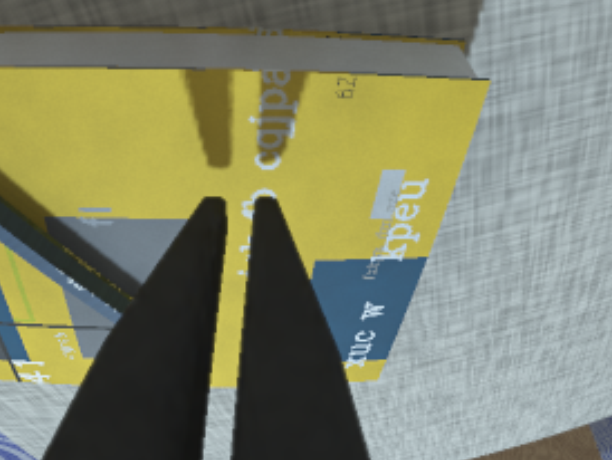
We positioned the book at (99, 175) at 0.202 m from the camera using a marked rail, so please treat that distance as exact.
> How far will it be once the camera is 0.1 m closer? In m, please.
0.102 m
